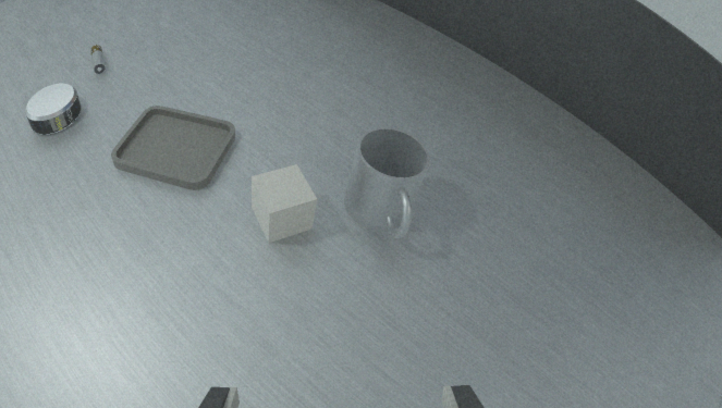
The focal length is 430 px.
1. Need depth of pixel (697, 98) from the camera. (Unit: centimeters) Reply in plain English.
58.2 centimeters from the camera.
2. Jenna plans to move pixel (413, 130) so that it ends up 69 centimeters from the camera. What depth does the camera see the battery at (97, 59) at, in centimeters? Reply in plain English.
Somewhere near 58.3 centimeters.
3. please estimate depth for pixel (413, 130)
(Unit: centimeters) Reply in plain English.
The camera is 62.9 centimeters from pixel (413, 130).
